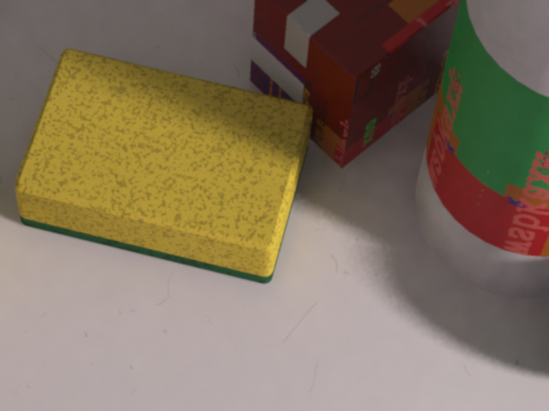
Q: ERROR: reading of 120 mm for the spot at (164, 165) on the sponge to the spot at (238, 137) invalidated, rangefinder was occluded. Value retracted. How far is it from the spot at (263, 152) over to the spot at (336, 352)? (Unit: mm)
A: ~86 mm
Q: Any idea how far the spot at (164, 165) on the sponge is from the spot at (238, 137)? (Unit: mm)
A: ~33 mm
